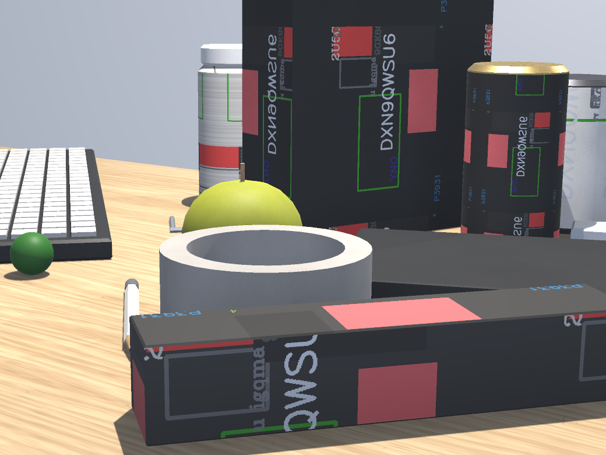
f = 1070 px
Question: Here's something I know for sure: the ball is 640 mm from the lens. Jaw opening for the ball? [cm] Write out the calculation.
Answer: Depth = 64.0 cm (given)
Edge pixels: (10, 253), (53, 253)
Size in the image = 53 - 10 = 43 px
Real size = depth * size in the image / focal length = 64.0 * 43 / 1070 = 2.6 cm
